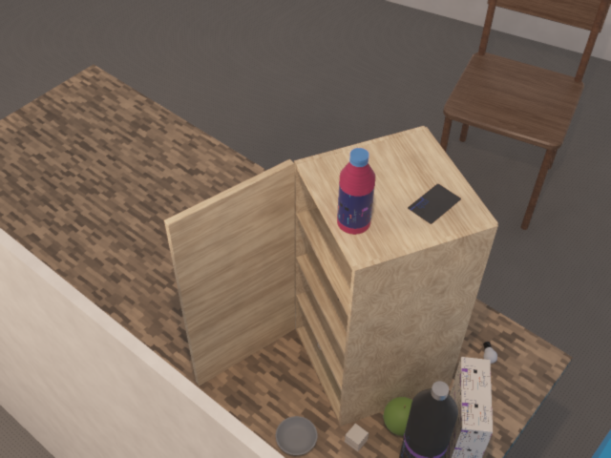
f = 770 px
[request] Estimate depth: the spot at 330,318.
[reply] 1.51 m.
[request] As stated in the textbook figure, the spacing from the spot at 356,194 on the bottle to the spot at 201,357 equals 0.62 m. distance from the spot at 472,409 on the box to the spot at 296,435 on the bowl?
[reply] 0.39 m.
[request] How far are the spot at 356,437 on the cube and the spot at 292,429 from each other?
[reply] 0.14 m.
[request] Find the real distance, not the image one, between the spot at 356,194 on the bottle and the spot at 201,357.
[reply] 0.62 m.
